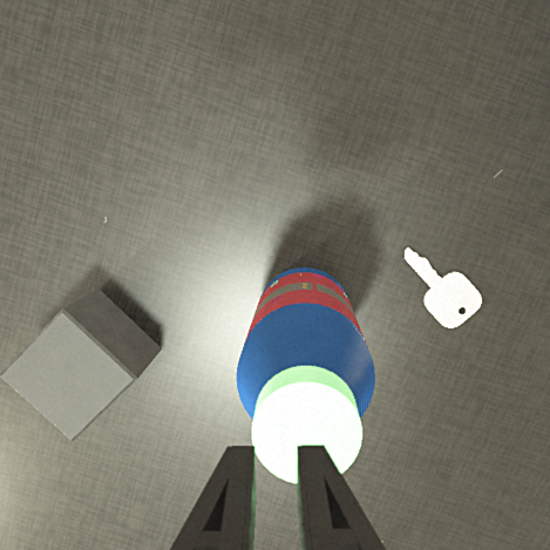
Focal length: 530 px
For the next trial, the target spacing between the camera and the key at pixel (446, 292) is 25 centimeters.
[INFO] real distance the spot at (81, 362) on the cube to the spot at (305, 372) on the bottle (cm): 13.1
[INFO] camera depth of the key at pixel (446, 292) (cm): 26.8
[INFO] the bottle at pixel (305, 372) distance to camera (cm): 14.9
